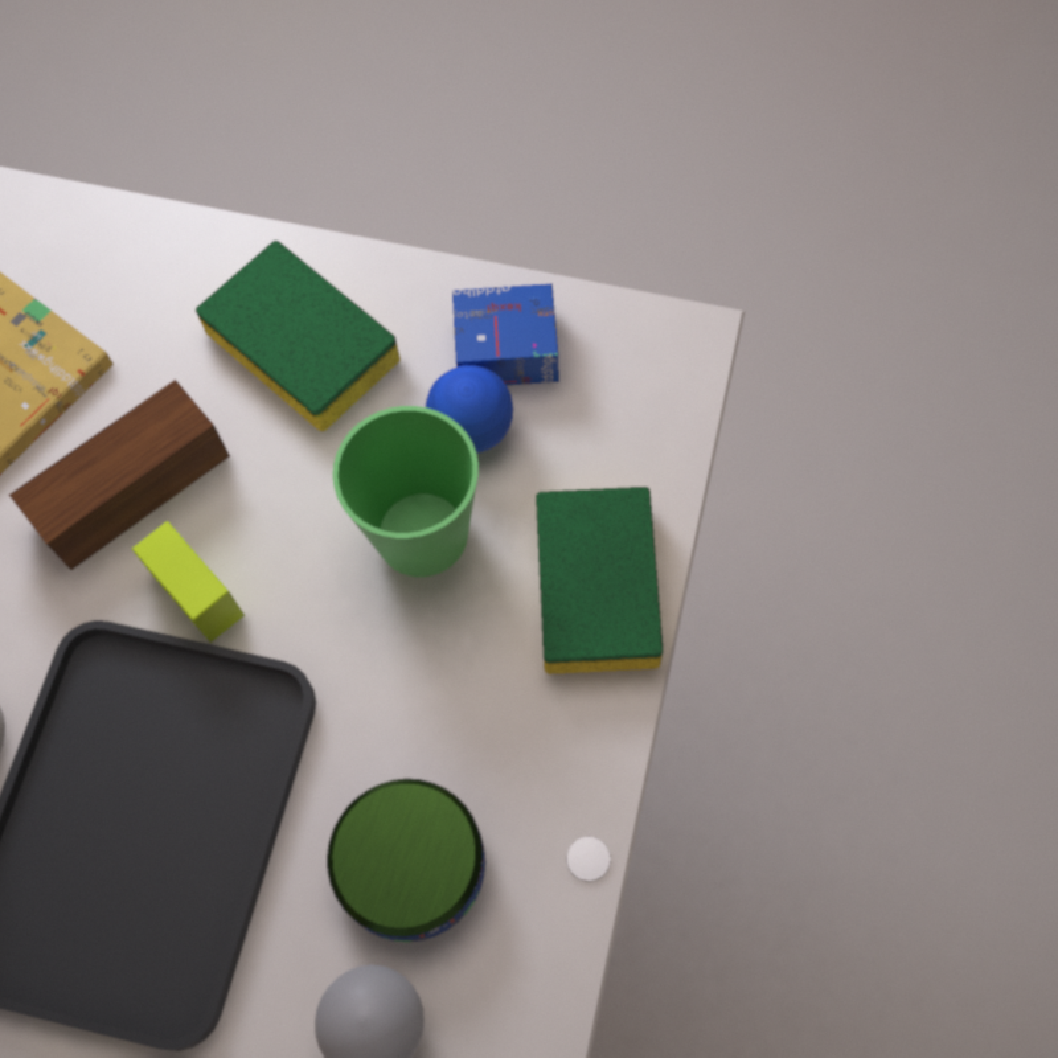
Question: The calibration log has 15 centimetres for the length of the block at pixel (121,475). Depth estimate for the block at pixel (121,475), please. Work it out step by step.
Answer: True size ≈ 15.0 cm (as stated)
Opposite edges: (38, 533), (204, 414)
Size in pixels = √((204 - 38)² + (533 - 414)²) = 204 px
Focal length ≈ 1410 px
Distance = focal length × true size / size in pixels = 1410 × 15.0 / 204 = 103.7 cm
